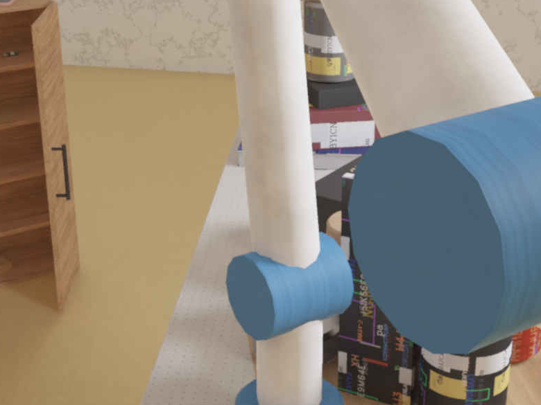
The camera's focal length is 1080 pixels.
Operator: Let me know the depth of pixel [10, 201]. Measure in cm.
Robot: Approx. 300.4 centimetres
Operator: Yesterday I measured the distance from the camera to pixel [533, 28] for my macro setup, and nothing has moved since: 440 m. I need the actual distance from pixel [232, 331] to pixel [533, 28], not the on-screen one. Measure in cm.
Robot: Approx. 359.1 centimetres
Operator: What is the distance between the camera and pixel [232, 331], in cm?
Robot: Approx. 106.4 centimetres
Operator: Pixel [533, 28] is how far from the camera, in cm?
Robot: That 440 m doesn't fit this picture. I'd estimate 437.8 centimetres.
